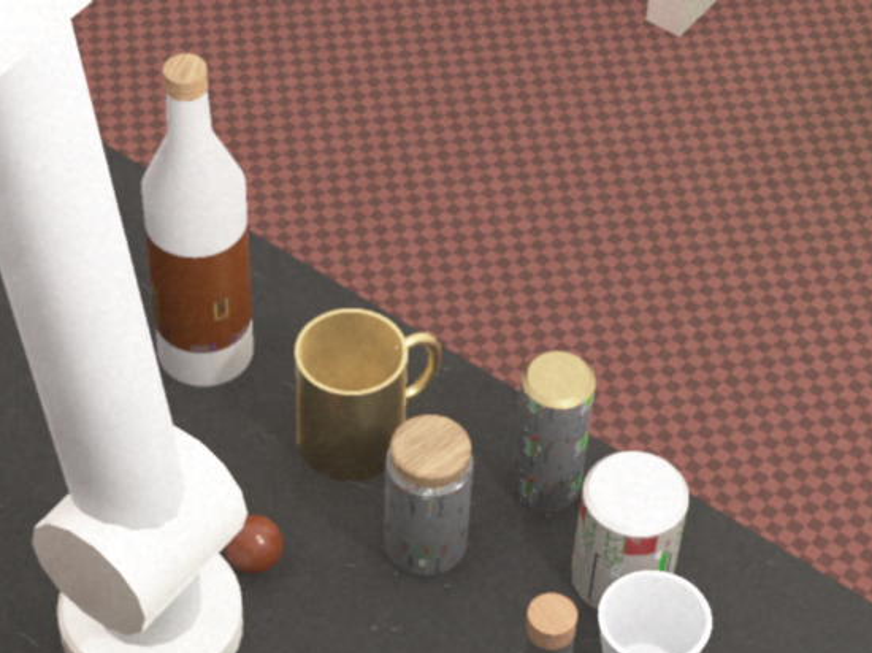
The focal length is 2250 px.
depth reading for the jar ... 1.58 m.
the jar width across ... 0.06 m.
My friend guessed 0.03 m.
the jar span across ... 0.06 m.
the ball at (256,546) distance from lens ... 1.64 m.
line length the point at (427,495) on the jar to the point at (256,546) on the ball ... 0.14 m.
